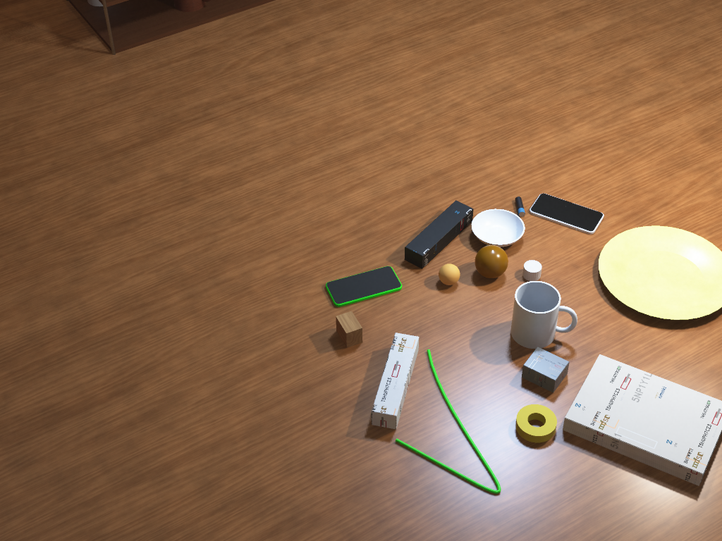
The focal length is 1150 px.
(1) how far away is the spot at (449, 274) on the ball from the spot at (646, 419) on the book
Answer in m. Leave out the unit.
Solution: 0.49
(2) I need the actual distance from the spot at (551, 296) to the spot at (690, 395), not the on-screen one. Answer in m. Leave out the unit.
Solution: 0.31
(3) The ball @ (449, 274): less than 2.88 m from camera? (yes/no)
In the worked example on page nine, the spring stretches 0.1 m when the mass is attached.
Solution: yes
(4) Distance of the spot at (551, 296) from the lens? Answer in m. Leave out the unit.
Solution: 2.17
